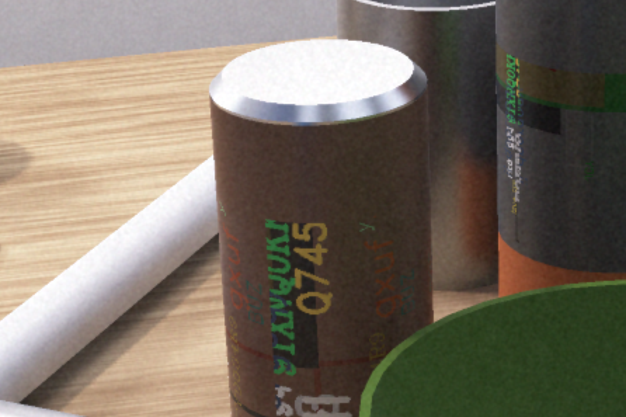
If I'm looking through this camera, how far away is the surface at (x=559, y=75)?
65.8 centimetres
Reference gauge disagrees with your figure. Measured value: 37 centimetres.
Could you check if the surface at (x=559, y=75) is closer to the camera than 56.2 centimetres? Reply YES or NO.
YES
